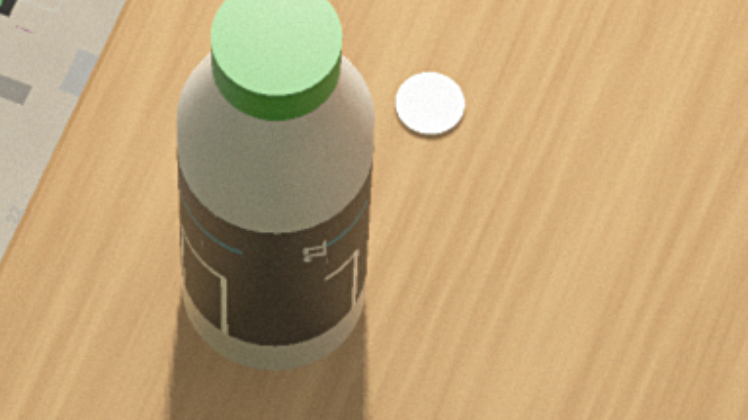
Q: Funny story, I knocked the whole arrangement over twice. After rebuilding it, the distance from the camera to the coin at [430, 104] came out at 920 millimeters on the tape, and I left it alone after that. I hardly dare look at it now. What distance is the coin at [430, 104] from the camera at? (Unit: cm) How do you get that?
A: Distance from the camera: about 92.0 cm (from the question)
So the depth is 92.0 cm.
